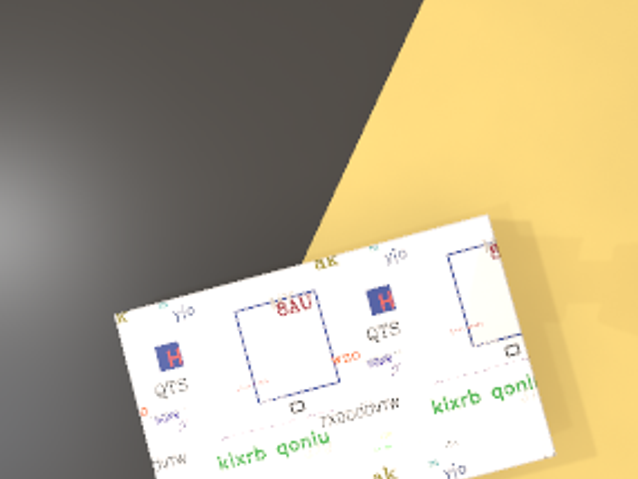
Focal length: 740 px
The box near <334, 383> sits 28.2 cm from the camera.
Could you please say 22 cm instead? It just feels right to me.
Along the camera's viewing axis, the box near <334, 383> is 28.2 cm out.
